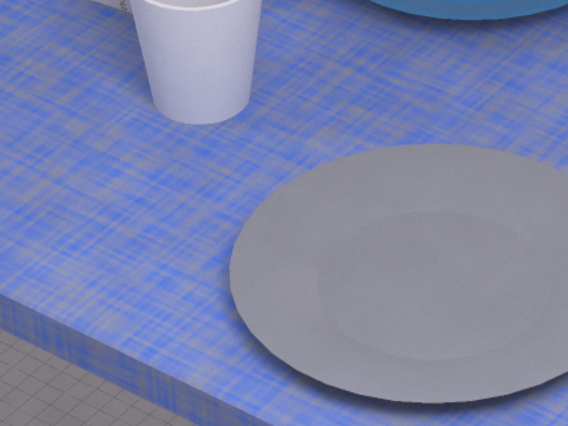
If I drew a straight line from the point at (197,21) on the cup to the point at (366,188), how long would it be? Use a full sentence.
The segment joining the point at (197,21) on the cup and the point at (366,188) has a length of 0.13 meters.
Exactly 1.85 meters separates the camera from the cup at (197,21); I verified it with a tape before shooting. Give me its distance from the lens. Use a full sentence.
The camera sees the cup at (197,21) at a depth of 1.85 meters.
